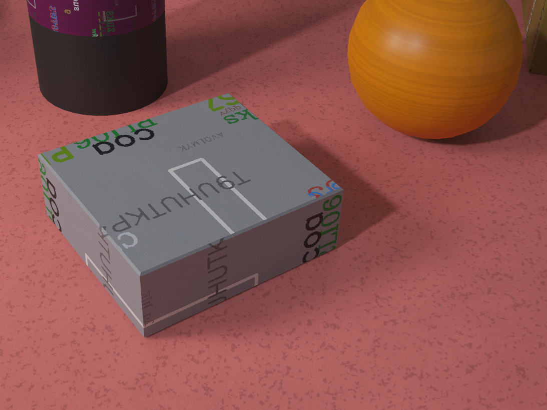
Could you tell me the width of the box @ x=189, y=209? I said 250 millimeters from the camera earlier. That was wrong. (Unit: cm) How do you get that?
Depth ≈ 32.1 cm
Endpoints: (77, 252), (296, 150)
Apparent size = sqrt((296 - 77)^2 + (252 - 150)^2) = 242 px
Focal length ≈ 860 px
Real size = depth * apparent size / focal length = 32.1 * 242 / 860 = 9.0 cm
